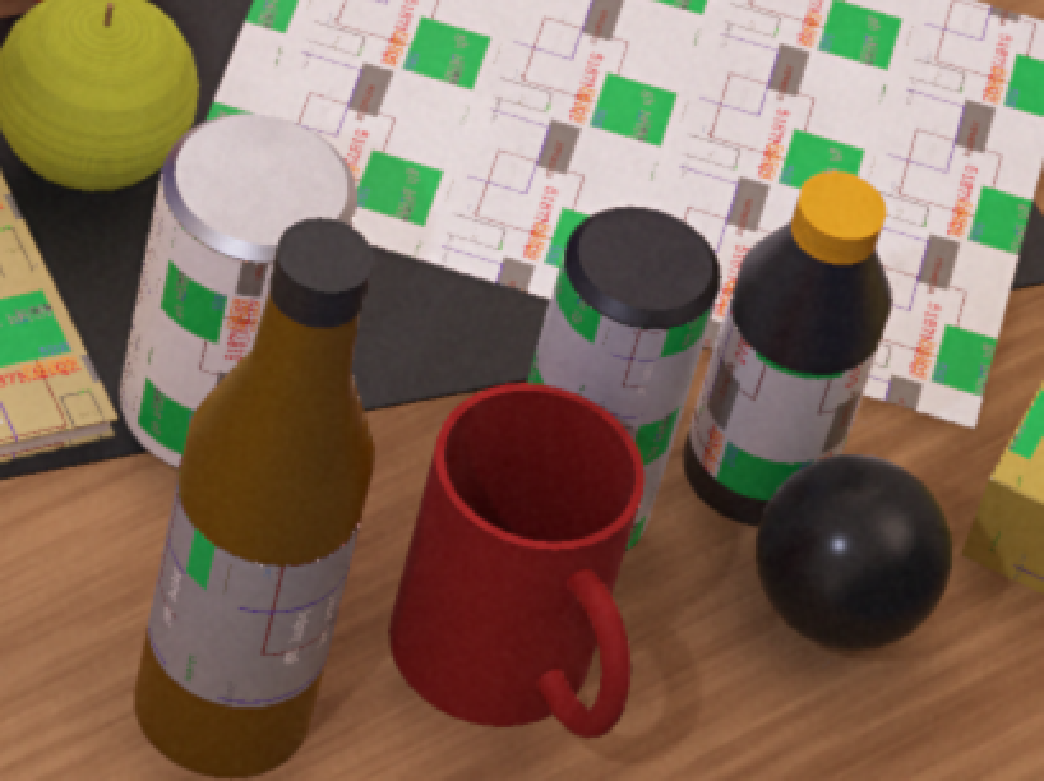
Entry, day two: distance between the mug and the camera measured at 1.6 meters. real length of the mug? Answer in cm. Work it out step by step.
Depth: about 160.0 cm (given)
Edge pixels: (502, 725), (538, 387)
Apparent size = sqrt((538 - 502)^2 + (725 - 387)^2) = 340 px
Focal length: about 5690 px
Actual size = depth * apparent size / focal length = 160.0 * 340 / 5690 = 9.6 cm
